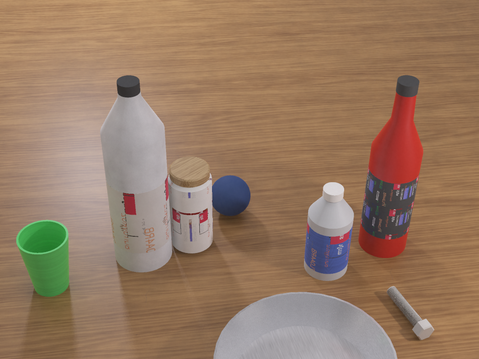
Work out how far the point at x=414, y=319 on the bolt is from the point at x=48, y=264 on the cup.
Straight line: 52.1 cm.
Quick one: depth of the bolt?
Depth: 112.3 cm.
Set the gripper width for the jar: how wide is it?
6.3 cm
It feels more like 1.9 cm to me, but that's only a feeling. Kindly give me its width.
About 6.3 cm across.
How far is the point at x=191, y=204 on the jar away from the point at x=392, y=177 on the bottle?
Around 29.7 cm, point to point.
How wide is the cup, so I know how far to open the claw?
That'd be about 6.2 cm.
